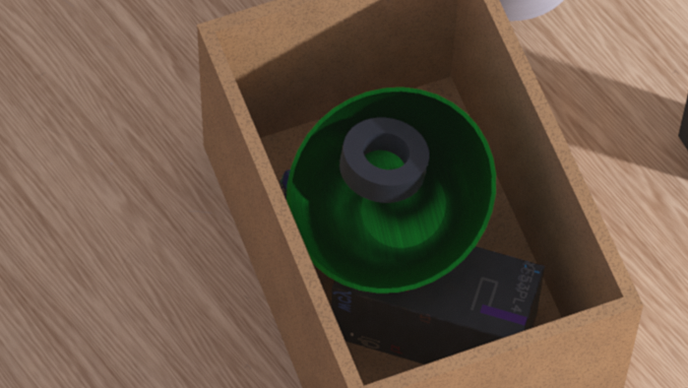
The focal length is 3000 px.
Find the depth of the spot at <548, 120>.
roughly 201 centimeters
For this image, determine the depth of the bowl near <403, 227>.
roughly 205 centimeters
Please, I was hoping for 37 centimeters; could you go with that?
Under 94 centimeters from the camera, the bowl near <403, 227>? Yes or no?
no
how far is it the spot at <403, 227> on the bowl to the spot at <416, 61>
roughly 17 centimeters
